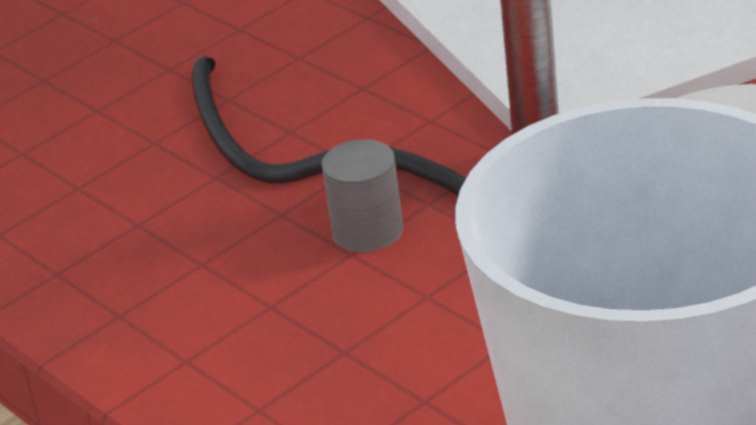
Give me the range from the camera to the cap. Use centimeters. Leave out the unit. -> 56.3
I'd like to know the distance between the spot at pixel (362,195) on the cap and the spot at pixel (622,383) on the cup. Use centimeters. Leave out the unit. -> 17.4
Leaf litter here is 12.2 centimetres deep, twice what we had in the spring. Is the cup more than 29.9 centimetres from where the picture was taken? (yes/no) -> Yes
